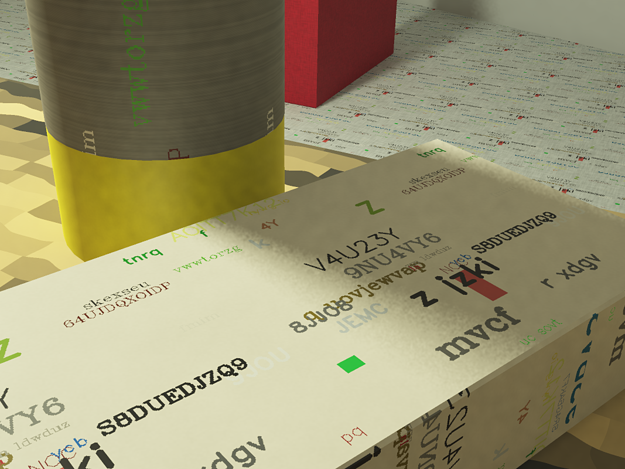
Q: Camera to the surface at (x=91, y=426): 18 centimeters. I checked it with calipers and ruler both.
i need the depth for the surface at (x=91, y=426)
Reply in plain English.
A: 18 centimeters.
